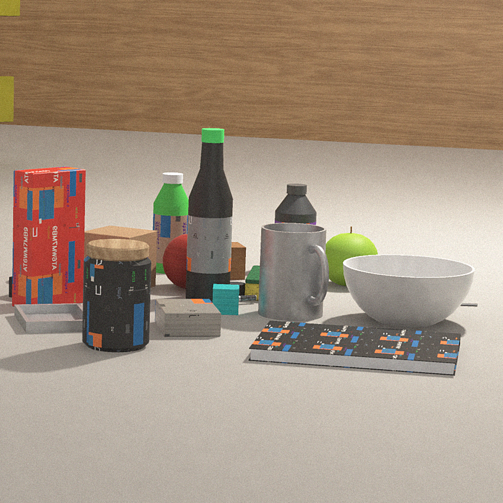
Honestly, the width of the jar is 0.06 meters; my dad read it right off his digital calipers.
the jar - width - 0.06 meters.
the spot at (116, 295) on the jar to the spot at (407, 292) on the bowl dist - 0.3 meters.
